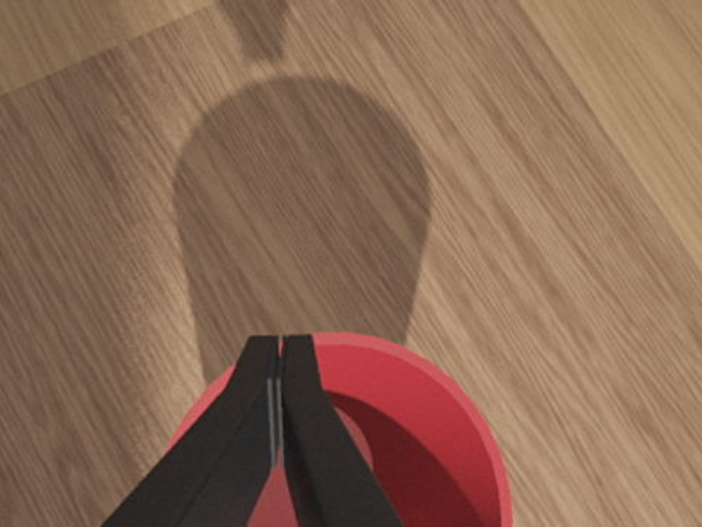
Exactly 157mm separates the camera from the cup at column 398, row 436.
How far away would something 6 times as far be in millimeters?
942mm

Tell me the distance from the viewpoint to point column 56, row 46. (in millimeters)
195mm

